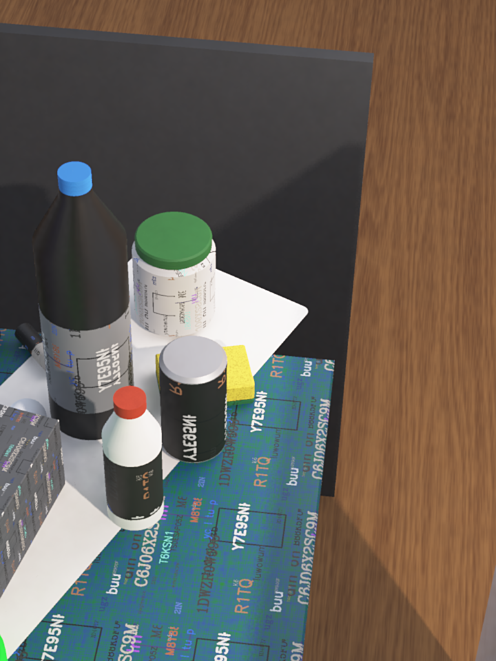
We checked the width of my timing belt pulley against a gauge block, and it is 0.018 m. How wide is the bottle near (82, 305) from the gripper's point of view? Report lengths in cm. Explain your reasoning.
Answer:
Depth ≈ 143.9 cm
Edge pixels: (39, 303), (129, 298)
Span in the image = √((129 − 39)² + (303 − 298)²) = 90 px
Focal length ≈ 1510 px
Physical span = depth × span in the image / focal length = 143.9 × 90 / 1510 = 8.6 cm
